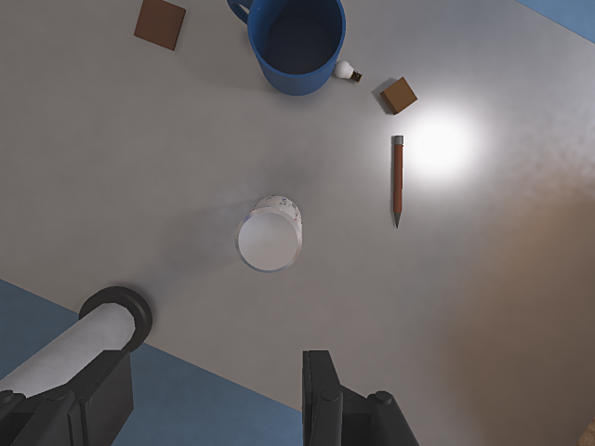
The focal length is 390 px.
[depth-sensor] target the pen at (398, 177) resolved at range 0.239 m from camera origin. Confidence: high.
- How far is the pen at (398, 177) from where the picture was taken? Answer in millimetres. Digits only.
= 239
